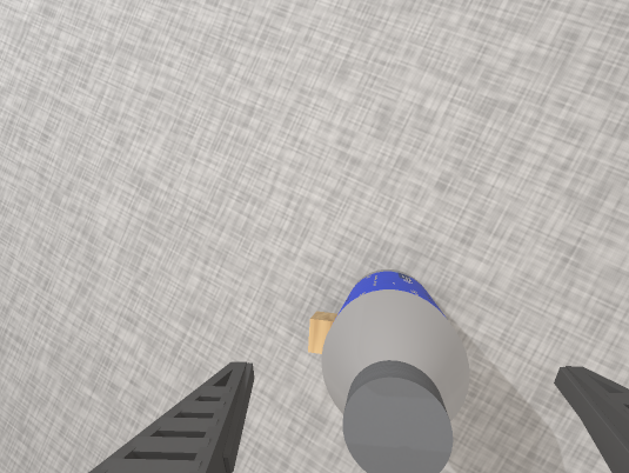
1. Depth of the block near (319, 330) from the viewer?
Depth: 23.1 cm.
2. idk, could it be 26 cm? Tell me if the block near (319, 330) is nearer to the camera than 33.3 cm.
yes
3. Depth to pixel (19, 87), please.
31.1 cm from the camera.
